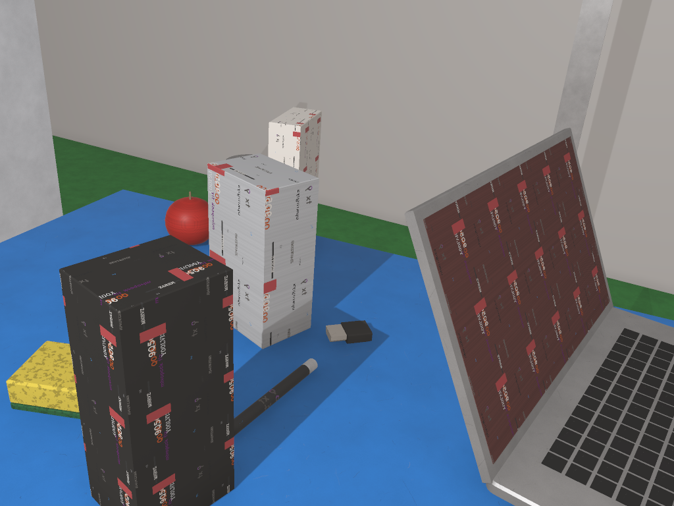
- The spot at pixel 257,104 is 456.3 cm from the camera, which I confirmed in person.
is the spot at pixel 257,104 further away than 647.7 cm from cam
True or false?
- False
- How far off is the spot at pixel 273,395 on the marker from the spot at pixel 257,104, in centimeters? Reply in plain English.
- I get 406.1 cm.
